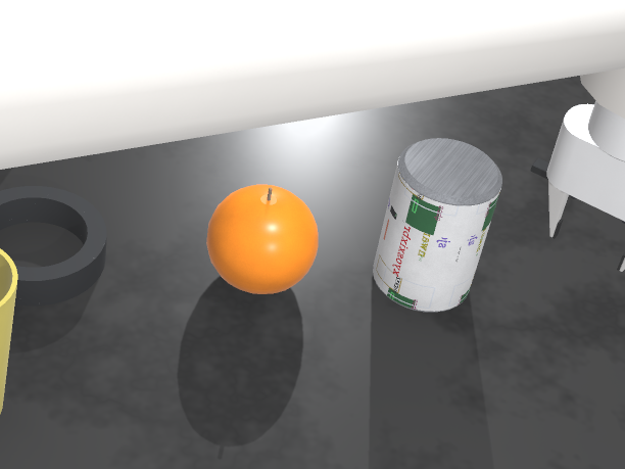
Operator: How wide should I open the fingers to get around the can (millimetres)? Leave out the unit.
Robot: 72
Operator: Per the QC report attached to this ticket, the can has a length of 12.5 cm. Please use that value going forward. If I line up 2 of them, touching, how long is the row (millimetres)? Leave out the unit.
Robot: 250
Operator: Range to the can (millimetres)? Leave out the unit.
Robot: 830
